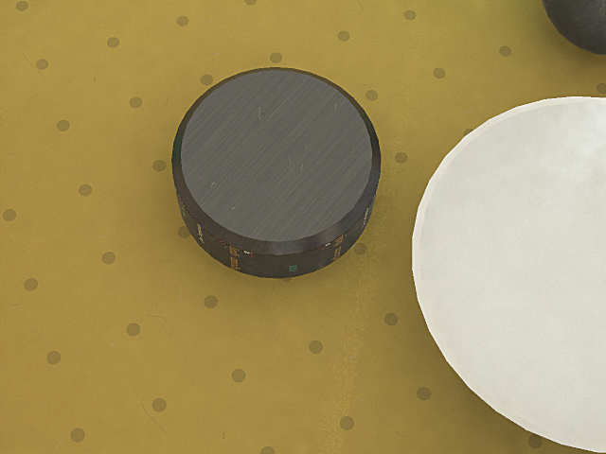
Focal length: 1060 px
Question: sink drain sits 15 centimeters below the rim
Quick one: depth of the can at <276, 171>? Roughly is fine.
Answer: 42 centimeters.

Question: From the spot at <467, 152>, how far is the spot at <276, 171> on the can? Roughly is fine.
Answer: 8 centimeters.

